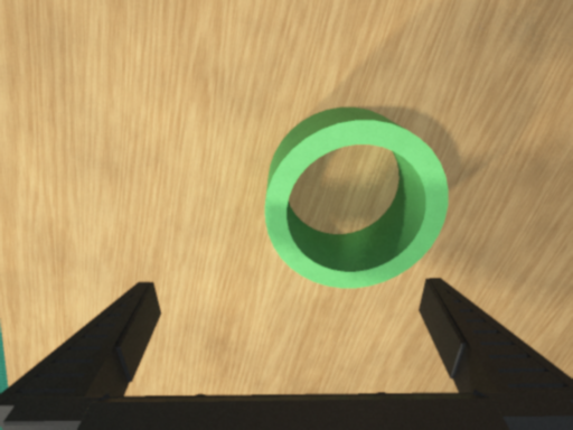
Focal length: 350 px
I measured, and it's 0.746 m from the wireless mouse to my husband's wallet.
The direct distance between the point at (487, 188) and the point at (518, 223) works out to 0.039 m.
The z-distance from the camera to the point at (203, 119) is 0.214 m.
